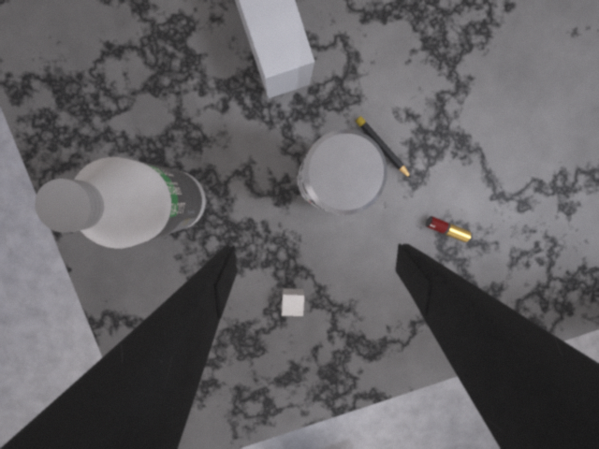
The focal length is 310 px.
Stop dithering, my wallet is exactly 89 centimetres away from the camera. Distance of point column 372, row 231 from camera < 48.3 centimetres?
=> yes
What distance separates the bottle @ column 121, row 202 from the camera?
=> It's roughly 20.2 centimetres from the lens.
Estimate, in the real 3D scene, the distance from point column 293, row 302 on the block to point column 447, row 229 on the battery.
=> Approximately 19.5 centimetres.
